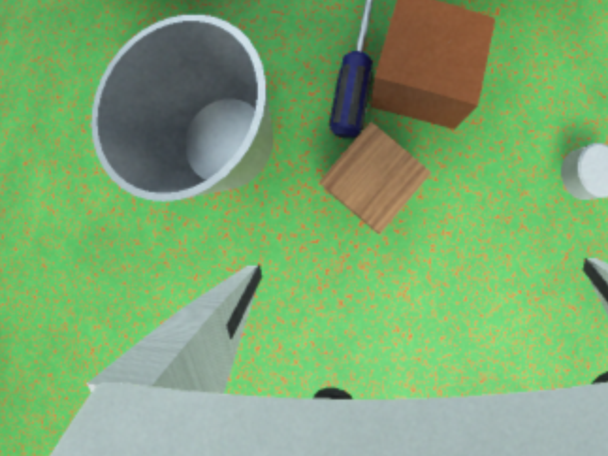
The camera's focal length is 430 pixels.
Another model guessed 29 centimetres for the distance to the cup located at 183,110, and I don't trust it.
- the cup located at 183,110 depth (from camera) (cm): 22.8
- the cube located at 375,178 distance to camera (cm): 19.5
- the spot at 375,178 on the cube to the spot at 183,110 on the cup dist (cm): 11.5
